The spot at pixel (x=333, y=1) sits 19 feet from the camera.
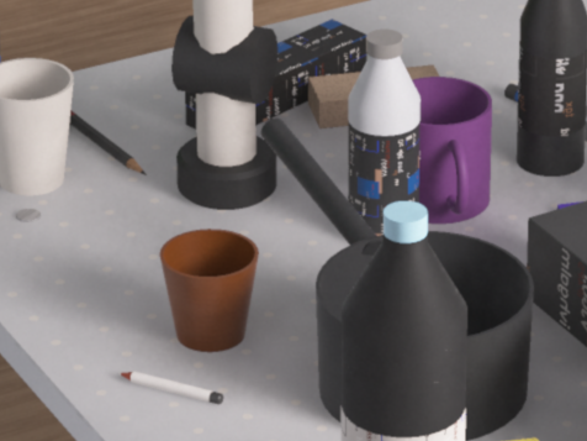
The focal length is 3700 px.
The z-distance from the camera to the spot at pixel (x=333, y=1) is 19 feet.
